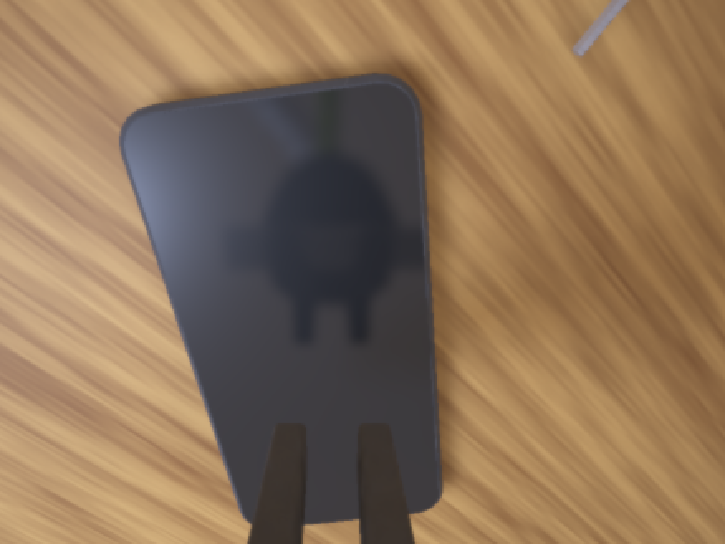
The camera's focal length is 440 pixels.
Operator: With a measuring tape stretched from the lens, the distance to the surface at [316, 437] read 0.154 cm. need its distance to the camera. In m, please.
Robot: It looks closer to 0.154m, so I'd double-check that 0.154 cm.
